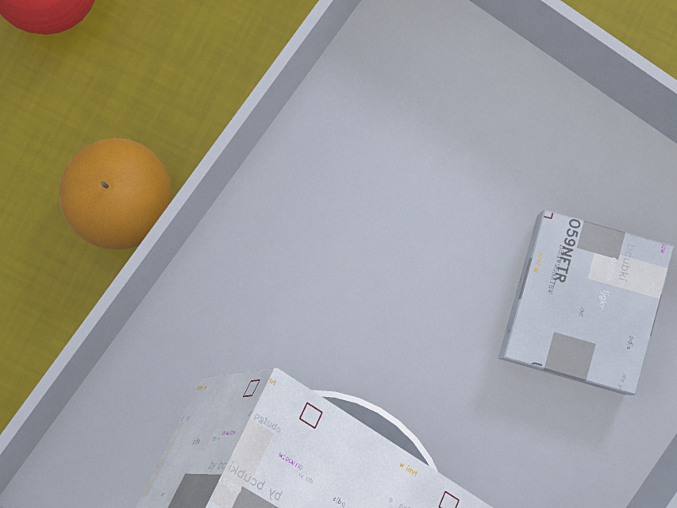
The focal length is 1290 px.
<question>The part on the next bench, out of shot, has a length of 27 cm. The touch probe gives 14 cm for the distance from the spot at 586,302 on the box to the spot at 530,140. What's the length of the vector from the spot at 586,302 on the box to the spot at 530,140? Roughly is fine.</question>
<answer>14 cm</answer>
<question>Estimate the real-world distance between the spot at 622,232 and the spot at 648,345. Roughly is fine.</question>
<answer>approx. 9 cm</answer>
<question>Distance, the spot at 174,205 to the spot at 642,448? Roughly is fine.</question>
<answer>approx. 40 cm</answer>
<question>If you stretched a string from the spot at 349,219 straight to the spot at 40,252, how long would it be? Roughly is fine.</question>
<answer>approx. 24 cm</answer>
